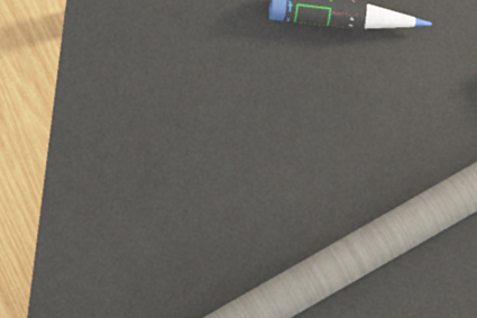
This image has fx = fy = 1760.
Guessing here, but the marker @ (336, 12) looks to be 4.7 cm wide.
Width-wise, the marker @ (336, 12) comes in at 1.6 cm.
